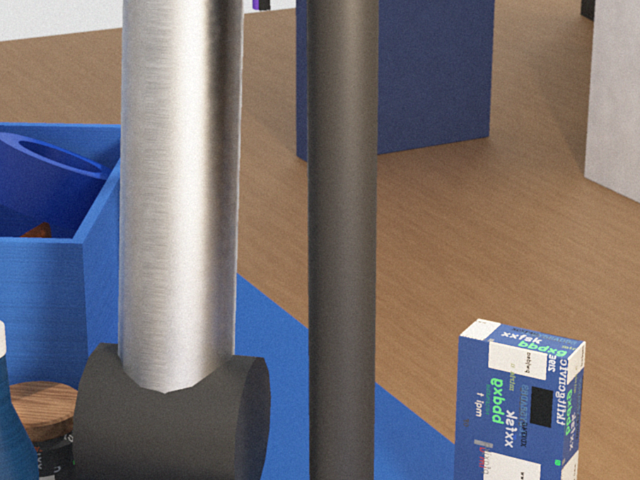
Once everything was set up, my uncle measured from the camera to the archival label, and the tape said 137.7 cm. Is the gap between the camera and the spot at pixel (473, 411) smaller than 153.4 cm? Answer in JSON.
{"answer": true}
